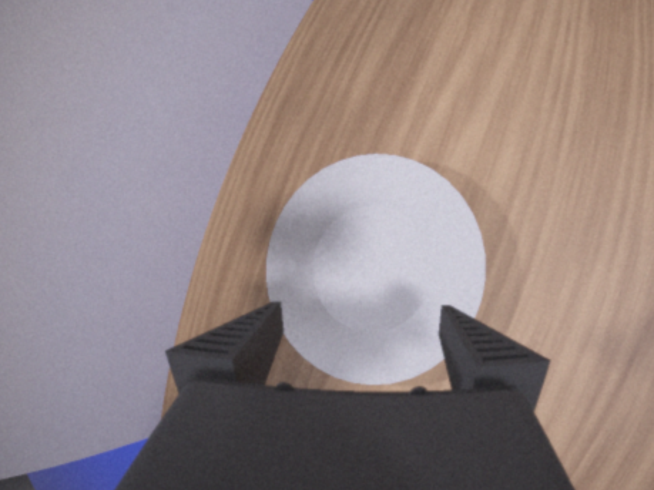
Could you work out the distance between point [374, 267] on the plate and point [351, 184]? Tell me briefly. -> Roughly 56 mm in a straight line.
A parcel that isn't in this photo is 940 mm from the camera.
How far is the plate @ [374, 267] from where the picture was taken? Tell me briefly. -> Approximately 219 mm.
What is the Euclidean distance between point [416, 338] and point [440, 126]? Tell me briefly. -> Somewhere around 140 mm.
